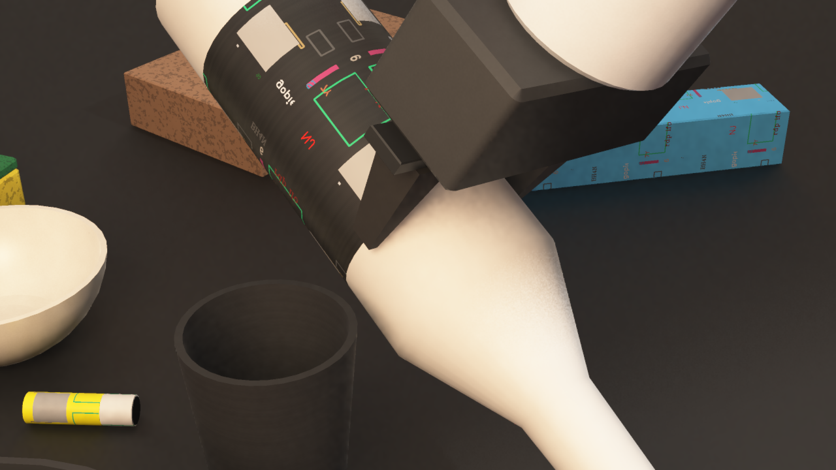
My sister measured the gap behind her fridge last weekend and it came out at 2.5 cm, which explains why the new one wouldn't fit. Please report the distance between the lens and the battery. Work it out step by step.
True size ≈ 5.2 cm
Opposite edges: (22, 407), (140, 410)
Size in pixels = √((140 - 22)² + (410 - 407)²) = 118 px
Focal length ≈ 1220 px
Depth = focal length × true size / size in pixels = 1220 × 5.2 / 118 = 53.8 cm
